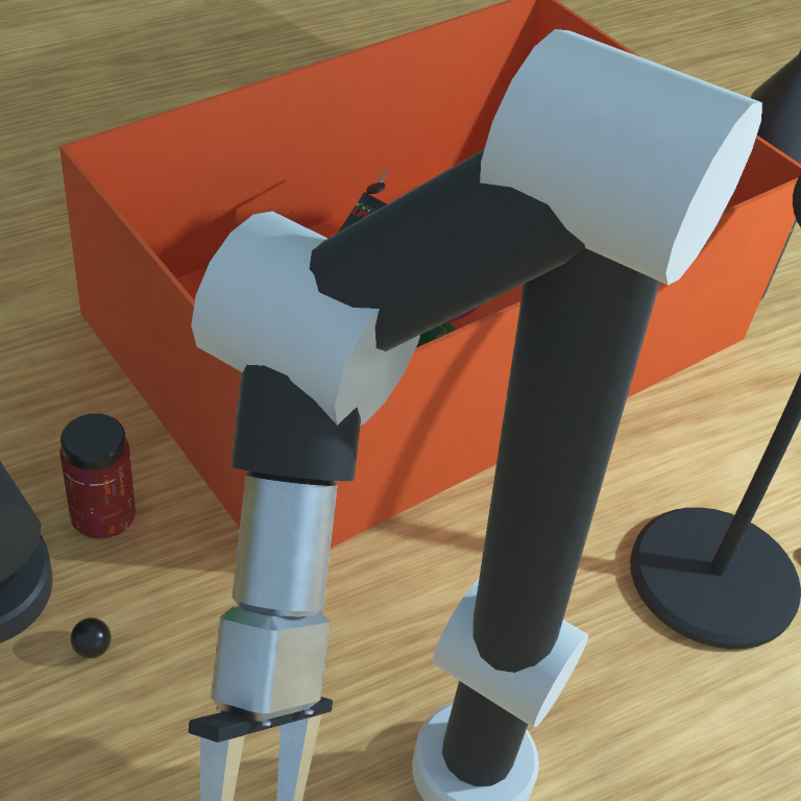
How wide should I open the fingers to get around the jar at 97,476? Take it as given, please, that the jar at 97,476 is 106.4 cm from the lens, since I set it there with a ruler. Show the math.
Distance = 106.4 cm (as stated)
Edge pixels: (64, 480), (130, 471)
Size in the image = sqrt((130 - 64)**2 + (480 - 471)**2) = 67 px
Focal length ~ 1220 px
Real size = distance * size in the image / focal length = 106.4 * 67 / 1220 = 5.8 cm
